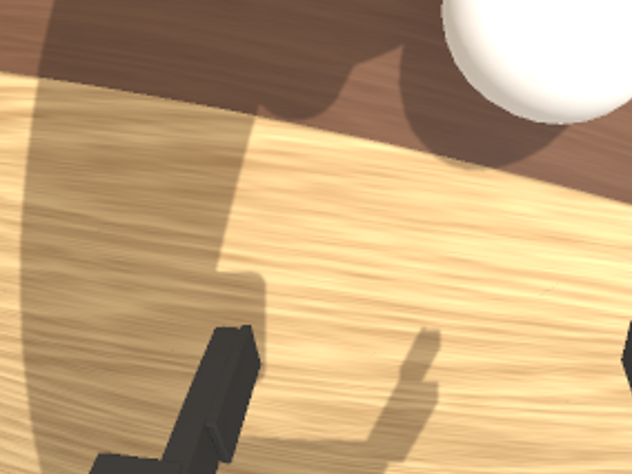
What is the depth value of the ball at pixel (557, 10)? roughly 12.3 cm
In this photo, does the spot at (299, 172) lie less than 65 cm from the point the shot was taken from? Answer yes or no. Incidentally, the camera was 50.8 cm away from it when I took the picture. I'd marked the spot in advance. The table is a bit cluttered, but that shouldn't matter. yes
